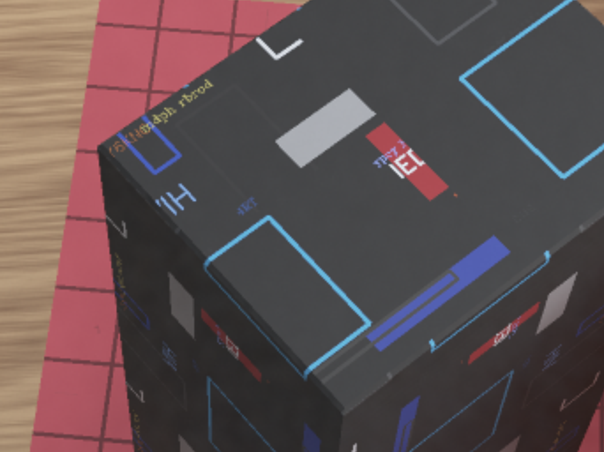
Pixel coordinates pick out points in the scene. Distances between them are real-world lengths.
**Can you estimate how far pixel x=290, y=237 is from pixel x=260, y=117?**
The direct distance between pixel x=260, y=117 and pixel x=290, y=237 works out to 2.5 centimetres.

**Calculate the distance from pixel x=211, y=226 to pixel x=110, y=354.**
Pixel x=211, y=226 and pixel x=110, y=354 are 18.4 centimetres apart.

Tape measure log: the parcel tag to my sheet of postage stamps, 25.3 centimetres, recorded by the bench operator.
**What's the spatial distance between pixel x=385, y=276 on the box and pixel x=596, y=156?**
In the real scene, pixel x=385, y=276 on the box and pixel x=596, y=156 are separated by 4.5 centimetres, point to point.

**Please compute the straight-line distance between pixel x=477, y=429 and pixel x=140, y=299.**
In the real scene, pixel x=477, y=429 and pixel x=140, y=299 are separated by 7.4 centimetres, point to point.

